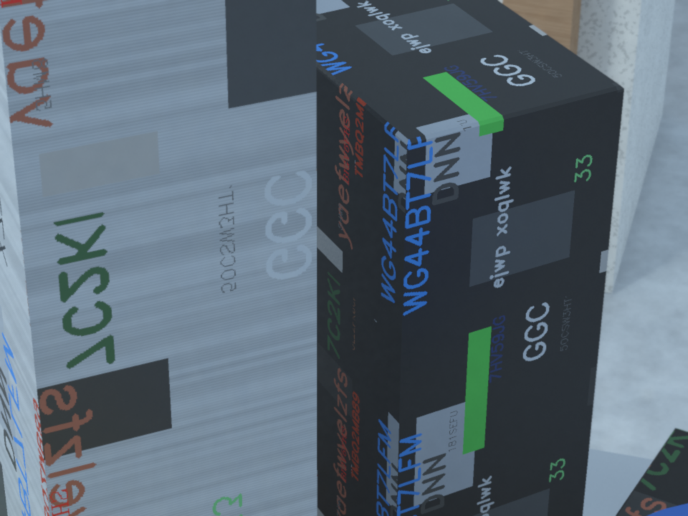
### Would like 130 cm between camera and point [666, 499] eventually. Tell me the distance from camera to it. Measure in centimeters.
About 60.8 cm.

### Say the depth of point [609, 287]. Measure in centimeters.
About 243.2 cm.

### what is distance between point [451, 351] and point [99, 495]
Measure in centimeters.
About 12.4 cm.

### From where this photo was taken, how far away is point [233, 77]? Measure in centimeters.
About 35.2 cm.

